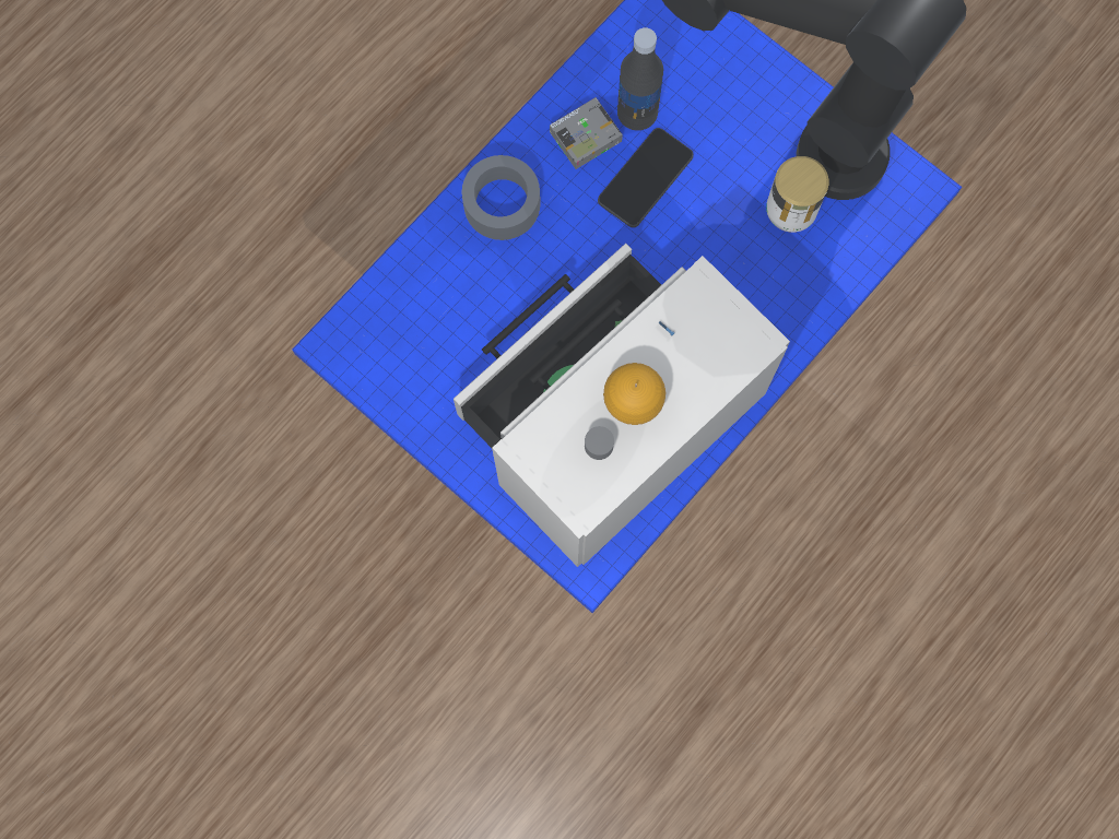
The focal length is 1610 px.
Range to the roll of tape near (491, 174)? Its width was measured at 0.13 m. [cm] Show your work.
True size ~ 13.0 cm (your figure)
Endpoints: (462, 197), (539, 197)
Apparent size = 539 - 462 = 77 px
Depth = focal length * true size / apparent size = 1610 * 13.0 / 77 = 271.8 cm
